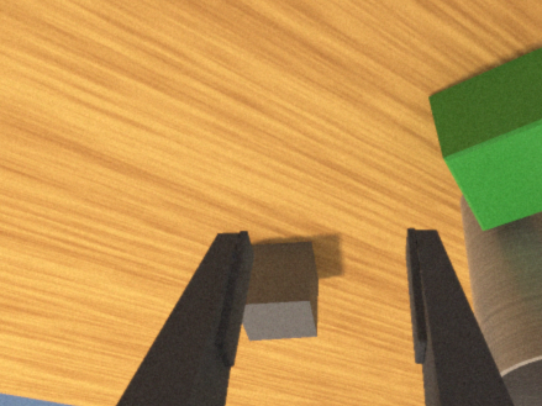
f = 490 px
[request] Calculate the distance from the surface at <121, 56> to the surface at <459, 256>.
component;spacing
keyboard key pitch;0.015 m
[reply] 0.232 m
